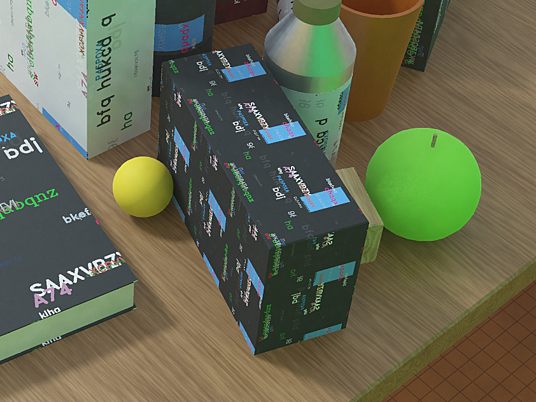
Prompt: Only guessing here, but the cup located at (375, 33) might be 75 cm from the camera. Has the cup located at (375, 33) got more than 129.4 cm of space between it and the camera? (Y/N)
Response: N

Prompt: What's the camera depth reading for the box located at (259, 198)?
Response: approx. 73.3 cm

